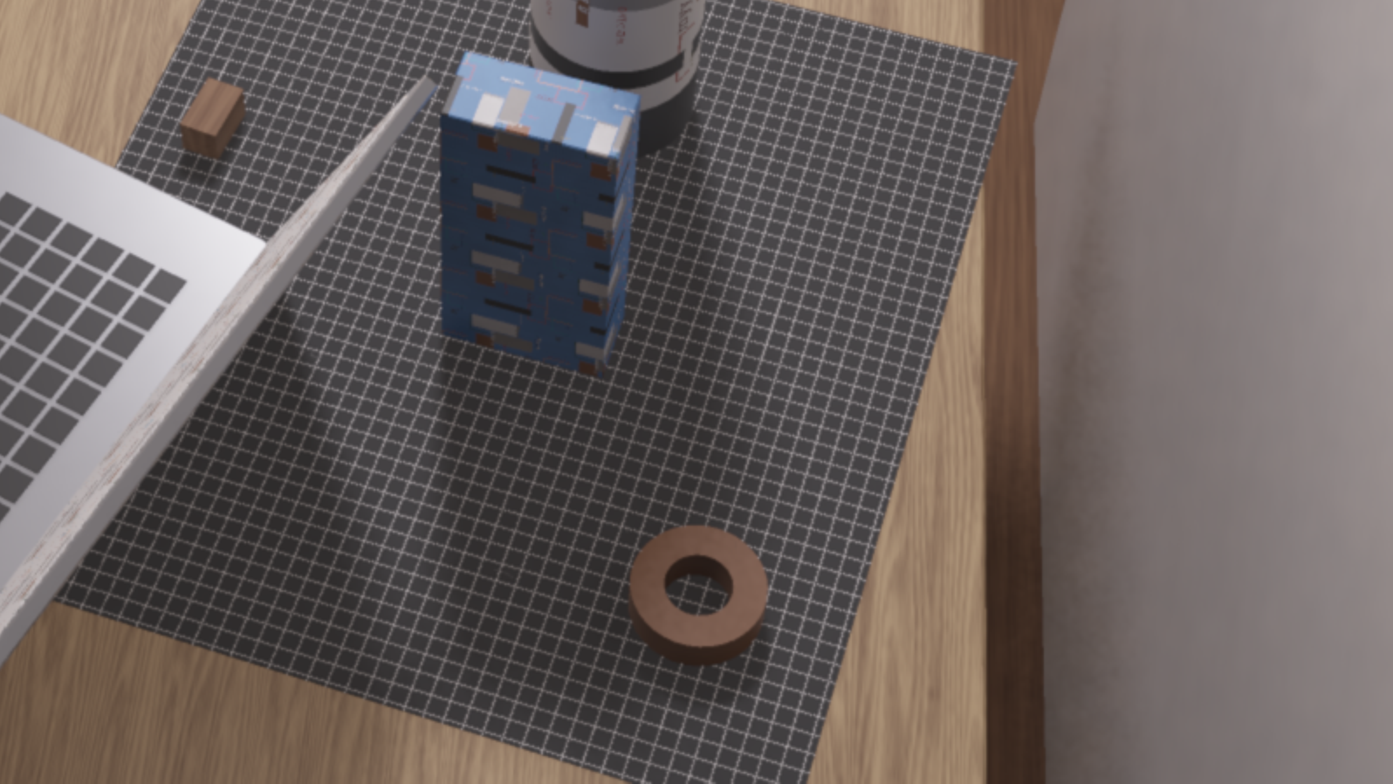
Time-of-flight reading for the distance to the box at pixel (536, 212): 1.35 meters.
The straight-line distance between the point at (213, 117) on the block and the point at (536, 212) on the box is 0.24 meters.
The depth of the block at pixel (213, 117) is 1.52 meters.
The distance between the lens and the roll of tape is 1.33 meters.
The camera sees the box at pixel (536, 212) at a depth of 1.35 meters.
